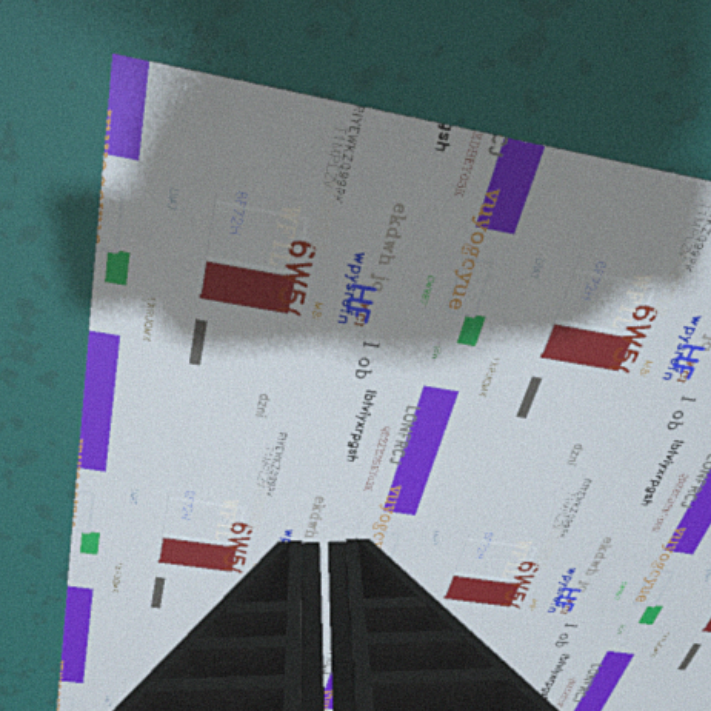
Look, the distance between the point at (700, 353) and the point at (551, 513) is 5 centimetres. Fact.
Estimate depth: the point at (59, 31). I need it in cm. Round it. The depth is 14 centimetres.
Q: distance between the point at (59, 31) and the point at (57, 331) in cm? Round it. It comes to 6 centimetres.
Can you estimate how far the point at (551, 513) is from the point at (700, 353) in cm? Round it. That's given as 5 centimetres.
